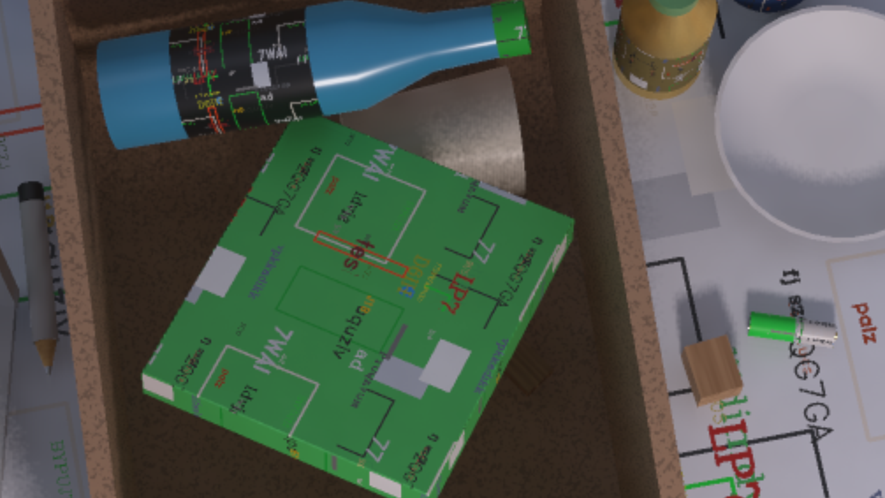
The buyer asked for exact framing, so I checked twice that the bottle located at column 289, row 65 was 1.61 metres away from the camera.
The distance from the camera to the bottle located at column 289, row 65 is 1.61 metres.
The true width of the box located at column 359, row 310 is 0.15 metres.
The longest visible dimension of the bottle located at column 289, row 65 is 0.21 metres.
